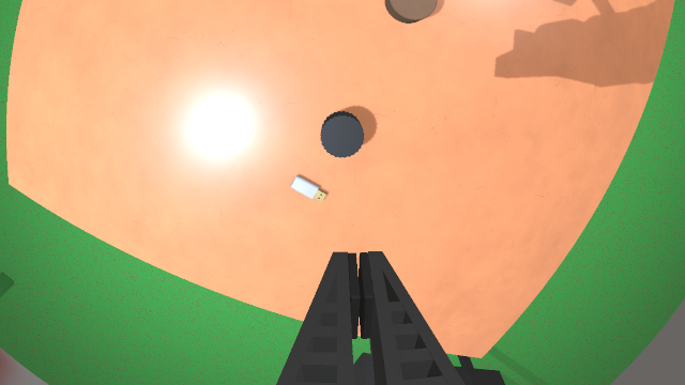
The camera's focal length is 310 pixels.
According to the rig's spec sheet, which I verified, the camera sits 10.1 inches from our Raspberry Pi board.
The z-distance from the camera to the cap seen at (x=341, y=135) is 12.5 inches.
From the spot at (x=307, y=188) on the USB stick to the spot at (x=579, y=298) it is 90.2 inches.
